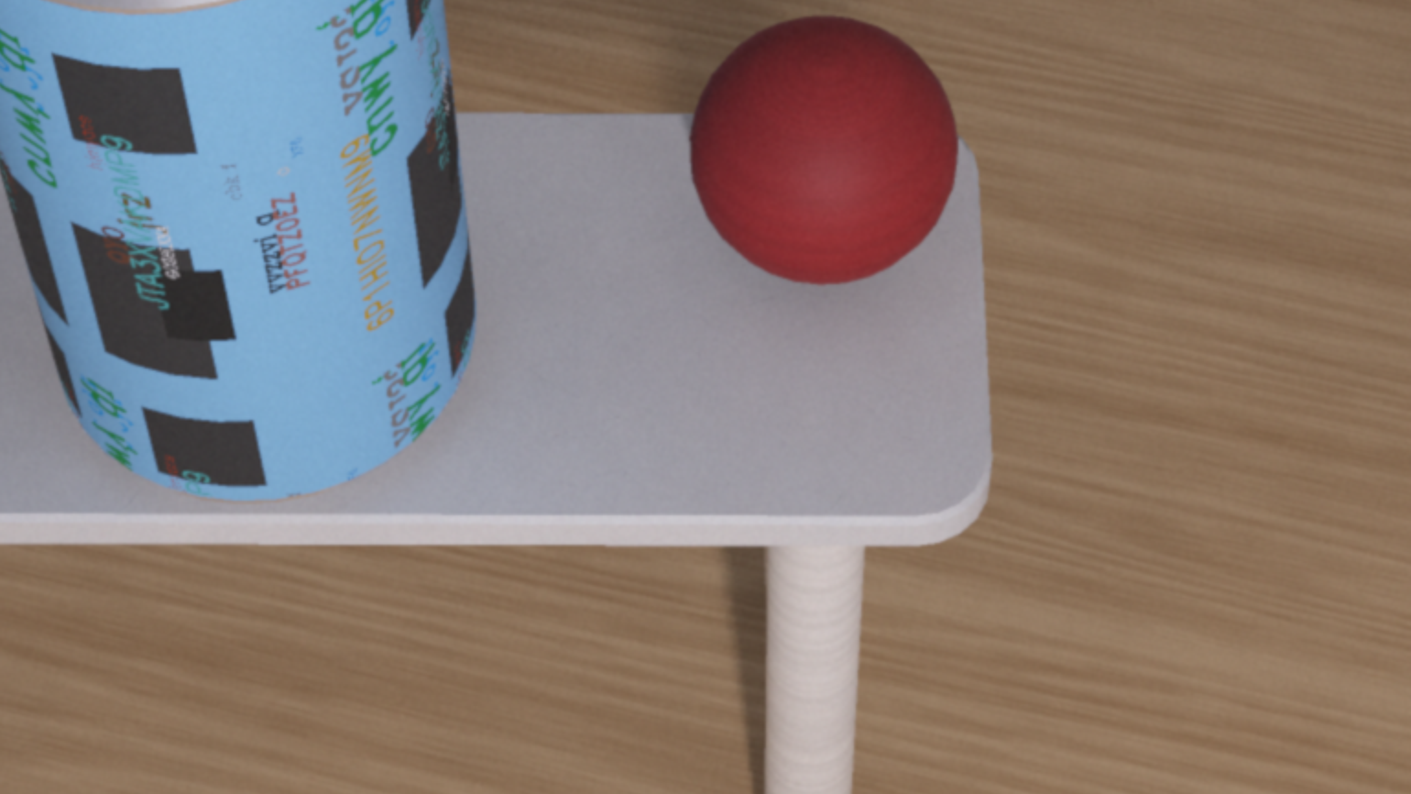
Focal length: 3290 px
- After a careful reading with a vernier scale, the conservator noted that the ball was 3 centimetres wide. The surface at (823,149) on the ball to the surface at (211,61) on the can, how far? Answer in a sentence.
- The surface at (823,149) on the ball and the surface at (211,61) on the can are 8 centimetres apart.
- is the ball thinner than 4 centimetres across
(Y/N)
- Y.
